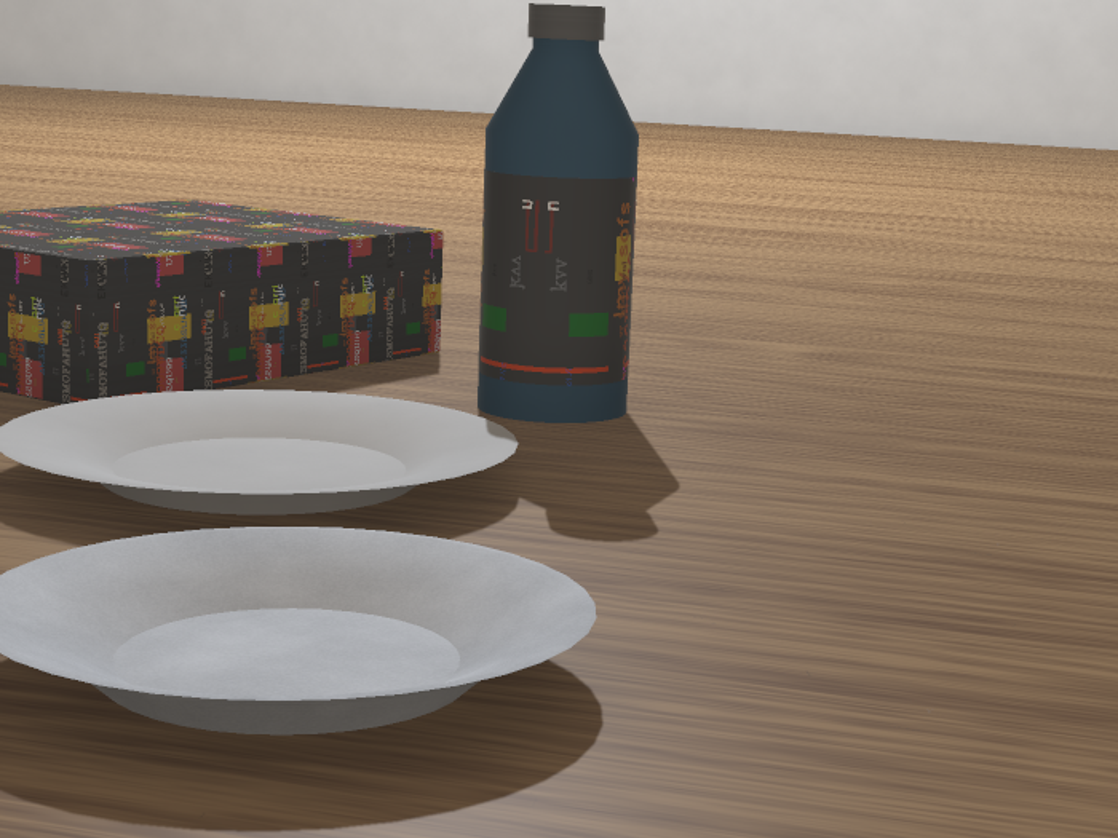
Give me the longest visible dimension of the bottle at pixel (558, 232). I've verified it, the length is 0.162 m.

0.162 m

